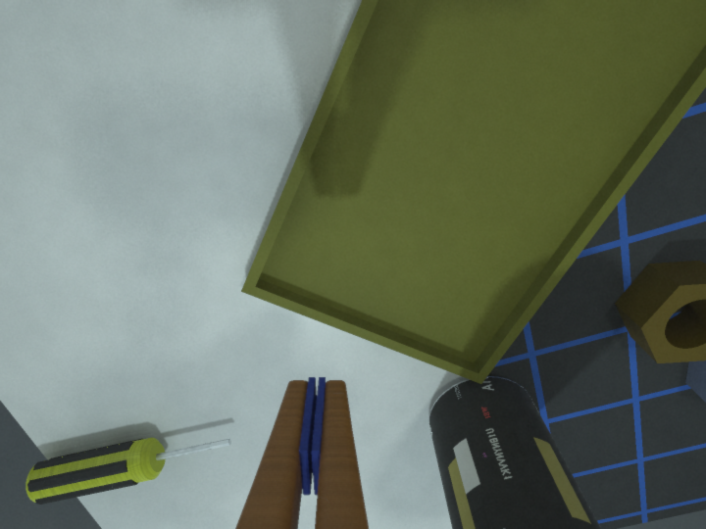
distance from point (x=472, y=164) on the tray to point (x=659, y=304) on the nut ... 0.096 m
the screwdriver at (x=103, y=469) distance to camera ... 0.217 m
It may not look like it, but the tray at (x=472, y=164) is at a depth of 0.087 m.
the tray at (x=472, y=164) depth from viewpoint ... 0.087 m
